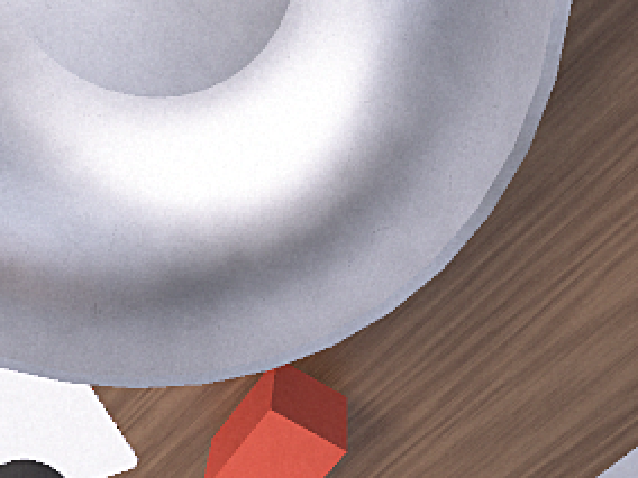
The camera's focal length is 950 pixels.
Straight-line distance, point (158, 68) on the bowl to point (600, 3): 0.106m.
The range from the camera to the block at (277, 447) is 0.252m.
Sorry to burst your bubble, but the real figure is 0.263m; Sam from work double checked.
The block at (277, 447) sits 0.263m from the camera.
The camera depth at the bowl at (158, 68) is 0.237m.
